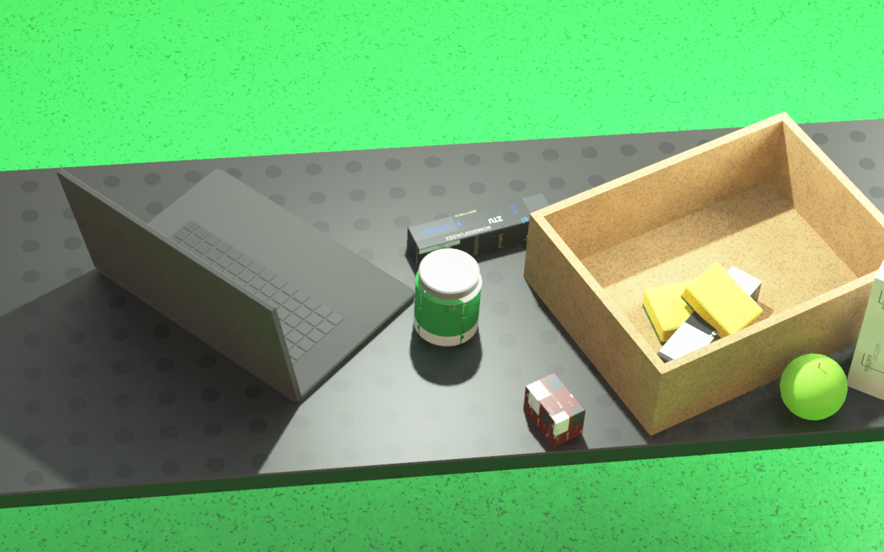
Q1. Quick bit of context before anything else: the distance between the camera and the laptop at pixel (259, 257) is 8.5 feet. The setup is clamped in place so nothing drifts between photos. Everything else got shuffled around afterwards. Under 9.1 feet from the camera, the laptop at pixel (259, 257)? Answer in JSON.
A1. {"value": true}

